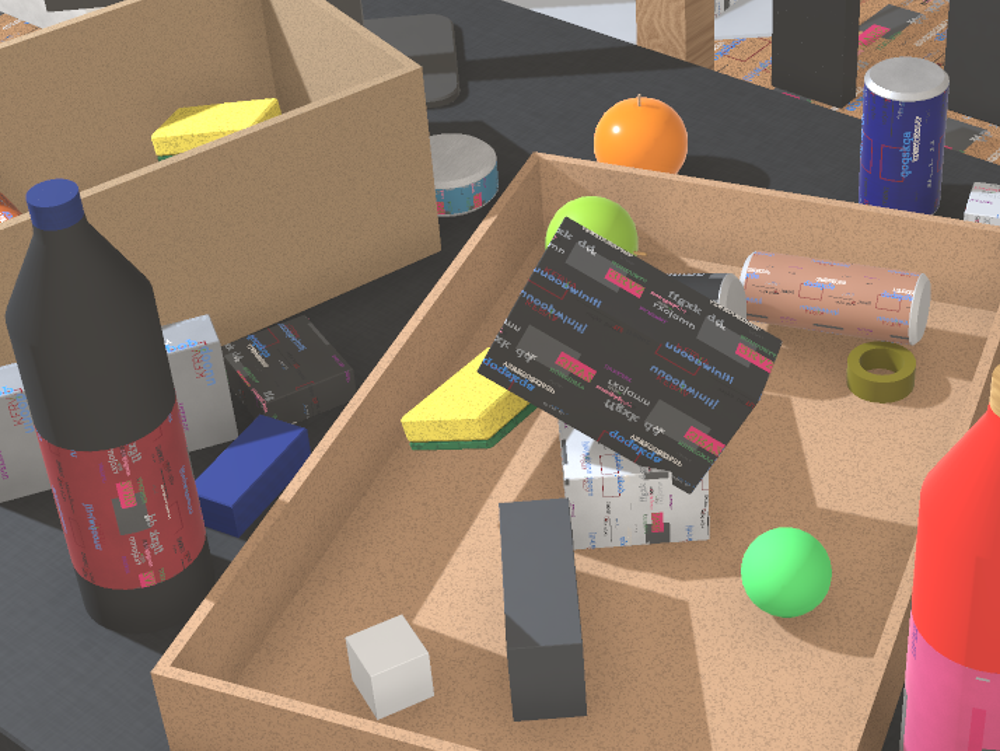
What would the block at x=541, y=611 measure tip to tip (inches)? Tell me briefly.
It's 5.6 inches long.
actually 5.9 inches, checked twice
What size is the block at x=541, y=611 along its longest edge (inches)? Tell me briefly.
You said it's 5.9 inches.
